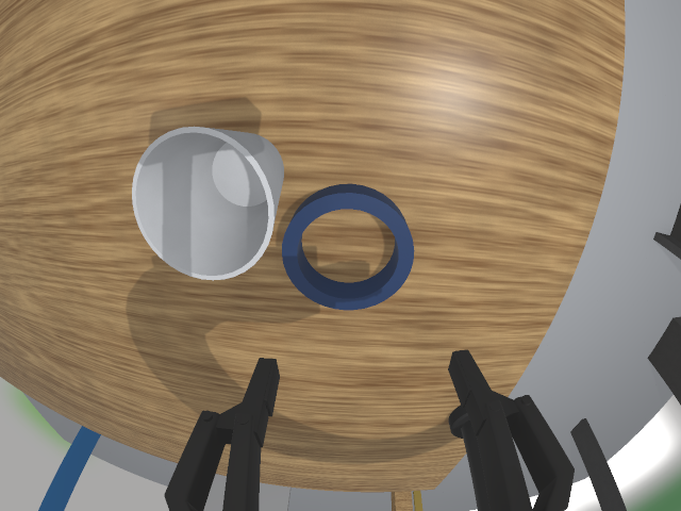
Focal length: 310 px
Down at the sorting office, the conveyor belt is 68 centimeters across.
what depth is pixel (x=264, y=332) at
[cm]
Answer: Pixel (x=264, y=332) sits about 30 centimeters away.
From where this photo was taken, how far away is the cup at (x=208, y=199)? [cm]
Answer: 21 centimeters, roughly.
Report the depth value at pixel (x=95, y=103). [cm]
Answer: It's 19 centimeters away.
